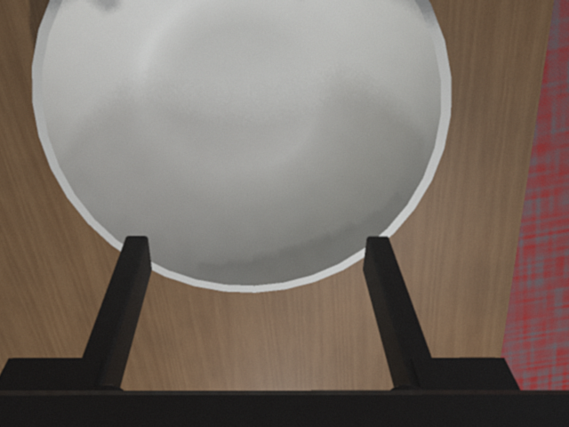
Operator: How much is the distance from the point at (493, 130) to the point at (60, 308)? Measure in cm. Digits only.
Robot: 19.3
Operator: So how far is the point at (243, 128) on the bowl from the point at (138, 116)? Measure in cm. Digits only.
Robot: 3.7
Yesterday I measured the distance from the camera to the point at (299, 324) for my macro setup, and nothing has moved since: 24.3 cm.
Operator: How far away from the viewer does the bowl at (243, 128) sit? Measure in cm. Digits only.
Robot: 19.4
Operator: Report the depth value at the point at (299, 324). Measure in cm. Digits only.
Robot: 24.3
